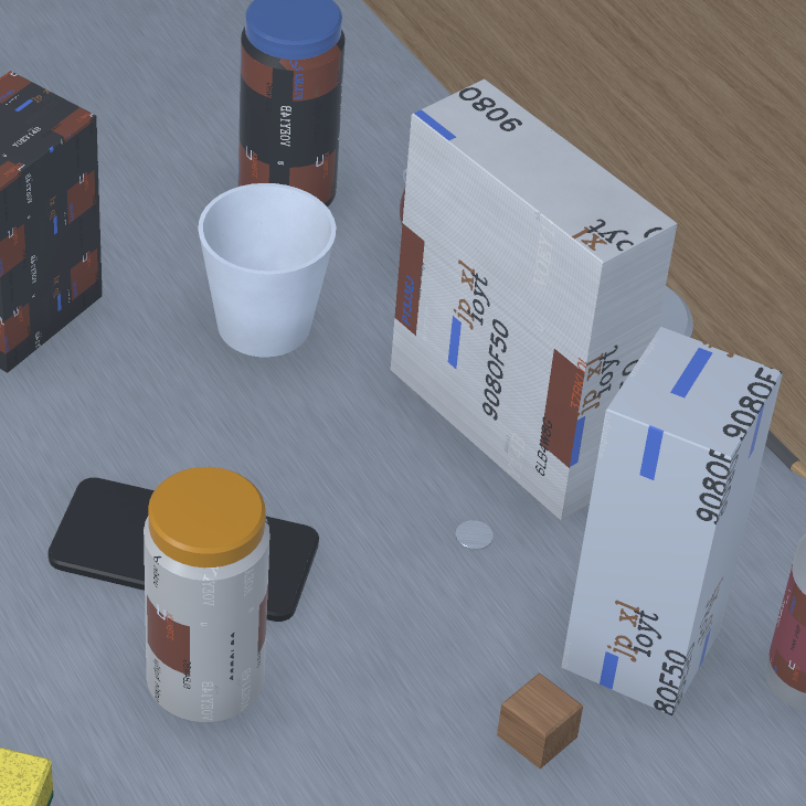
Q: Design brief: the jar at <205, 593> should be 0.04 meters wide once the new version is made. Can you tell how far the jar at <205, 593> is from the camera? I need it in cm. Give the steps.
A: Actual span ≈ 6.4 cm
Edge pixels: (145, 594), (266, 594)
Span in the image = 266 - 145 = 121 px
Focal length ≈ 2430 px
Distance from the camera = focal length · actual span / span in the image = 2430 · 6.4 / 121 = 128.5 cm
